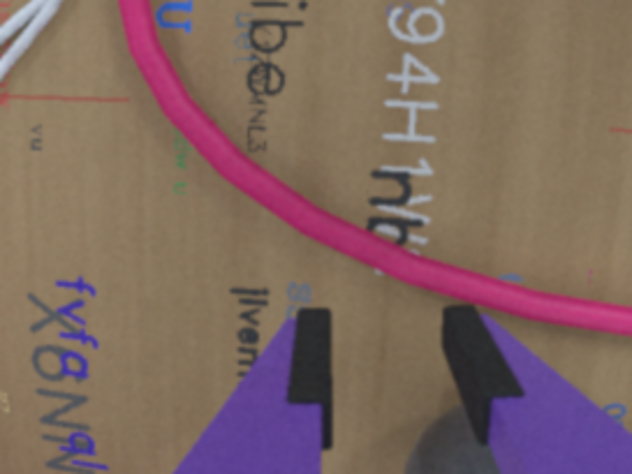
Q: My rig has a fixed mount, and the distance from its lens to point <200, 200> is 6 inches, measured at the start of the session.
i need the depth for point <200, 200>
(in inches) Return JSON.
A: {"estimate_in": 6}
